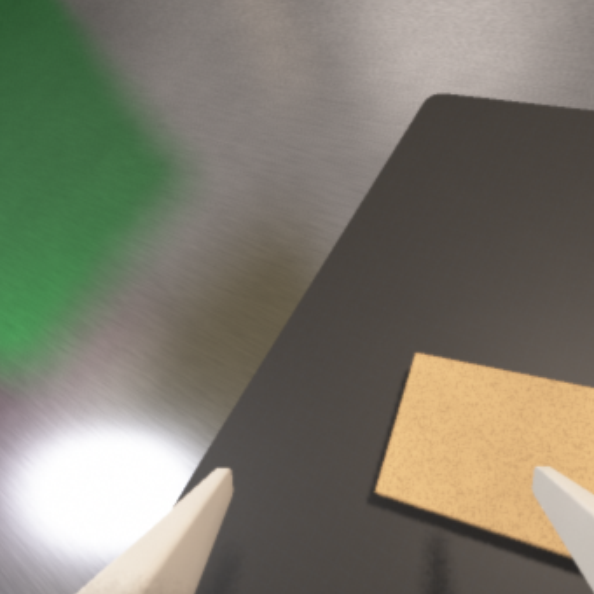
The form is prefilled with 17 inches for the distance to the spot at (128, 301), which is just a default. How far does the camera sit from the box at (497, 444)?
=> 6.9 inches.
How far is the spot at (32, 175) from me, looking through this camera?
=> 19.7 inches.
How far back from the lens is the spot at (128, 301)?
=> 13.7 inches.
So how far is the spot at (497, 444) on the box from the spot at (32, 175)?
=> 20.6 inches.
